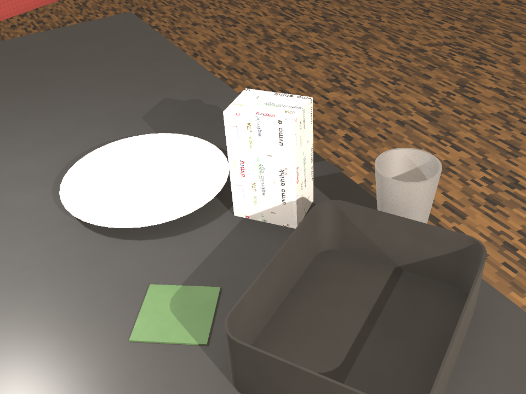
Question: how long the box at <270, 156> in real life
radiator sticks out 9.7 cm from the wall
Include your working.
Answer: Distance ≈ 76.9 cm
Endpoints: (267, 91), (269, 222)
Span in pixels = √((269 - 267)² + (222 - 91)²) = 131 px
Focal length ≈ 590 px
True span = distance × span in pixels / focal length = 76.9 × 131 / 590 = 17.1 cm
